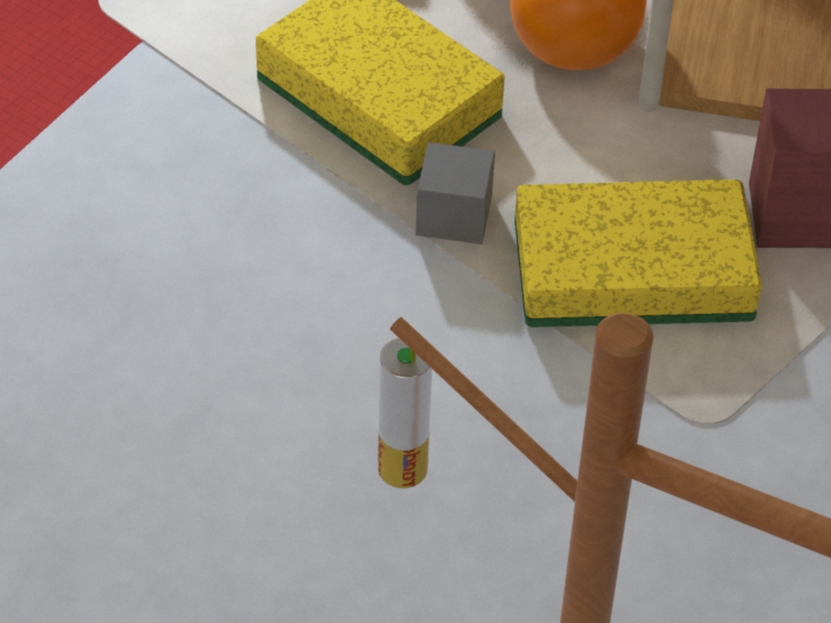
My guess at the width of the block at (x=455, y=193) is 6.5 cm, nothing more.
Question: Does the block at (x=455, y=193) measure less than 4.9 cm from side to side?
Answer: Yes

